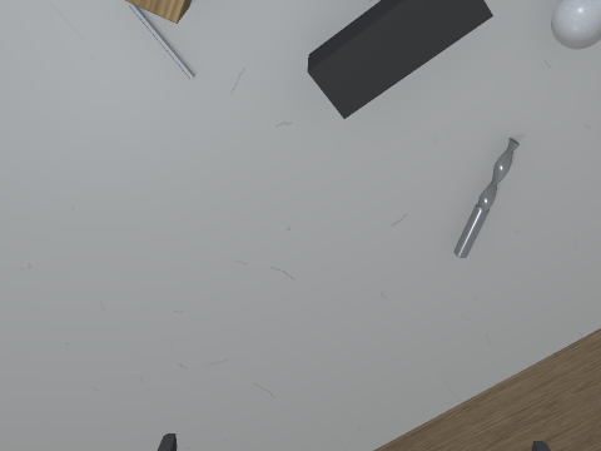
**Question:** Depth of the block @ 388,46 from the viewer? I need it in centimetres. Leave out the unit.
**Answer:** 30.1

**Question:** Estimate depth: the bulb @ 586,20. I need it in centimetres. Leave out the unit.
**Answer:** 29.4

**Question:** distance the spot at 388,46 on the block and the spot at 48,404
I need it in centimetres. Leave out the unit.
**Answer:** 35.1

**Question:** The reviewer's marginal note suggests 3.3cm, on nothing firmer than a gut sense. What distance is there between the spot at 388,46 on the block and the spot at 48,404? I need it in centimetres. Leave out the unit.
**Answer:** 35.1

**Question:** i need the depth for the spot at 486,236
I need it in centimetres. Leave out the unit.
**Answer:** 38.6

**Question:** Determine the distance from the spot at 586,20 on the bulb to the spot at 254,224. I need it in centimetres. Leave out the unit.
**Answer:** 20.5

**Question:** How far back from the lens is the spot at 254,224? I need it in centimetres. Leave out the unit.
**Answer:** 38.6

